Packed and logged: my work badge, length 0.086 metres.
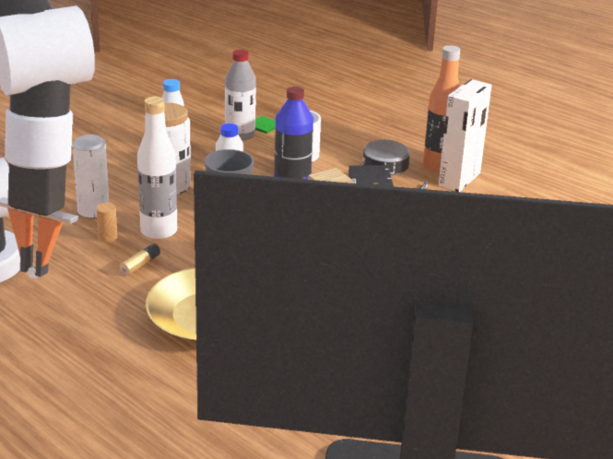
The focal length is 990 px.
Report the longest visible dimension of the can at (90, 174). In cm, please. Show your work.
Distance from the camera ≈ 163.2 cm
Endpoints: (88, 134), (93, 217)
Size in pixels = sqrt((93 - 88)^2 + (217 - 134)^2) = 83 px
True size = distance from the camera * size in pixels / focal length = 163.2 * 83 / 990 = 13.7 cm
